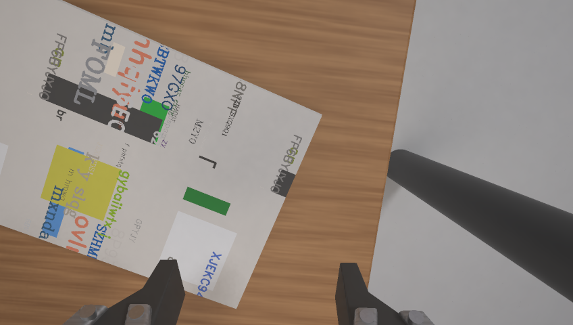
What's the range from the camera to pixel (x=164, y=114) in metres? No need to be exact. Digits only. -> 0.19
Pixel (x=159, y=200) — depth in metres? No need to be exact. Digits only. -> 0.2
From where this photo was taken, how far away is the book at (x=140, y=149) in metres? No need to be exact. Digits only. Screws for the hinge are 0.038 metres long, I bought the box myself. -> 0.19
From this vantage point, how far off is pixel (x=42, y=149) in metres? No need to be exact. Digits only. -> 0.19
